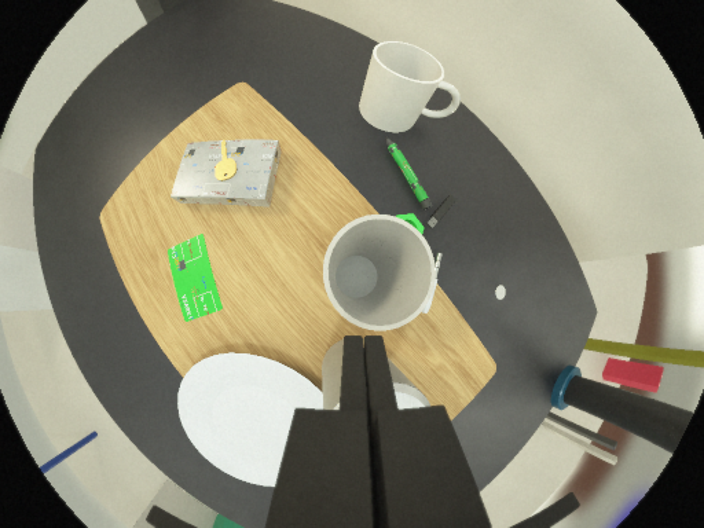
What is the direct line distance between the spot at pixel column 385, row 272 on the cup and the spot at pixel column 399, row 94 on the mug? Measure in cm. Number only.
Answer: 18.4
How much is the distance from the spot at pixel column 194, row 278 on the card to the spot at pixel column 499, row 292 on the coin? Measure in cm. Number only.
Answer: 36.7
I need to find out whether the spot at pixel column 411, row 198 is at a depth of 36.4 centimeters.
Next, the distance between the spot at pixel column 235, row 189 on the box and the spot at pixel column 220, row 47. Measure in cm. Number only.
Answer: 34.2
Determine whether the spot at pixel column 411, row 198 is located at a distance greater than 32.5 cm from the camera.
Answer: No.
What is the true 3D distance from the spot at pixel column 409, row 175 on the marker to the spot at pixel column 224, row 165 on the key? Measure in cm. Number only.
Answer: 20
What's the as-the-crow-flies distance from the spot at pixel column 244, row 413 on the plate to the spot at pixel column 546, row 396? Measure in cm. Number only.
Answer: 48.4
